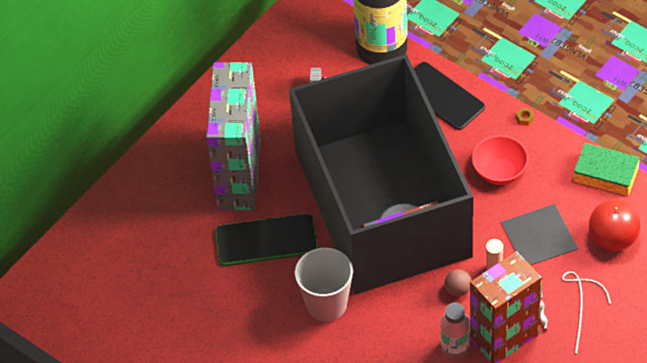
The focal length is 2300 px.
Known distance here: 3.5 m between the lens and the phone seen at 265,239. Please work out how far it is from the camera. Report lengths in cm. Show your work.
Depth = 350.0 cm, as given
Answer: 350.0 cm
